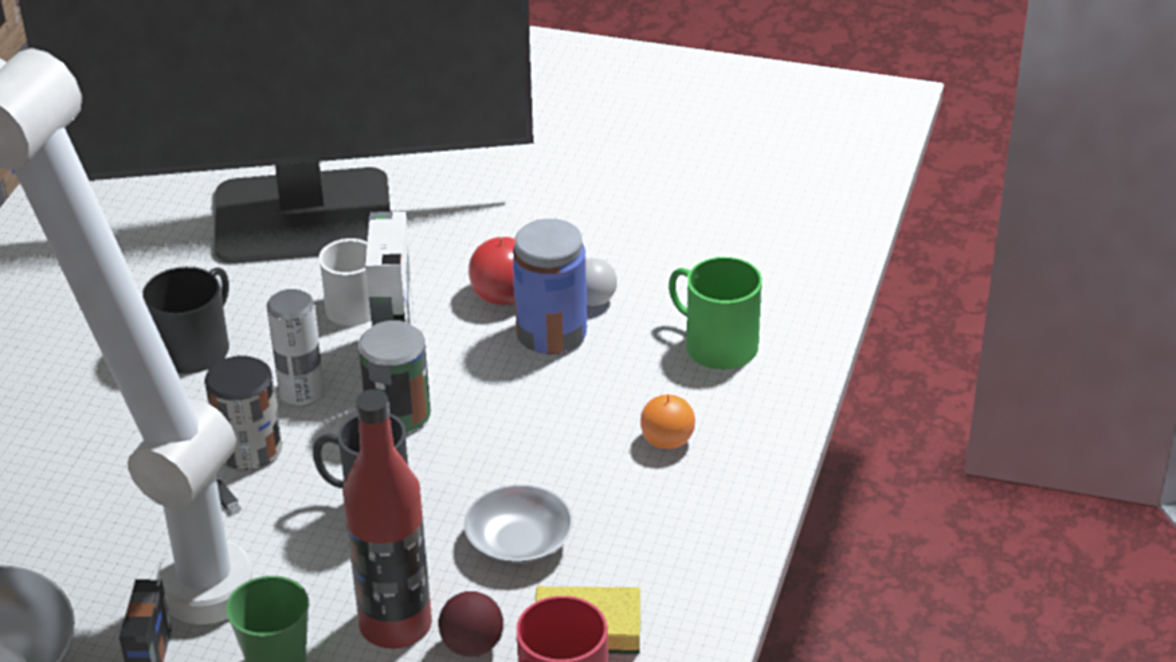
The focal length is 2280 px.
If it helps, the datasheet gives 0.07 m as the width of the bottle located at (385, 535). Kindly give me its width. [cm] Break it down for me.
Physical size = 7.0 cm (your figure)
Answer: 7.0 cm
